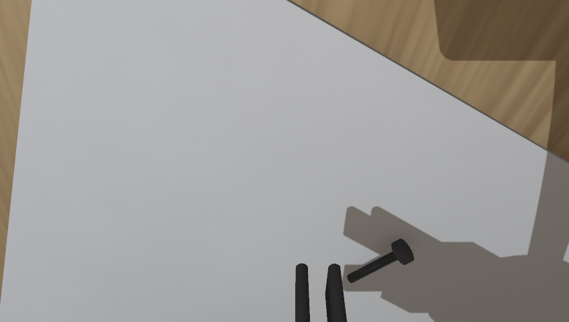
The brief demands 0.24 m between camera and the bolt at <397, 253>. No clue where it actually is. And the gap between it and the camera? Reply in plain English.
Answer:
The bolt at <397, 253> is at a depth of 0.18 m.
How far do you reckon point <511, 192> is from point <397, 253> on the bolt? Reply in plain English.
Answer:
Going straight from point <397, 253> on the bolt to point <511, 192> covers 0.06 m.
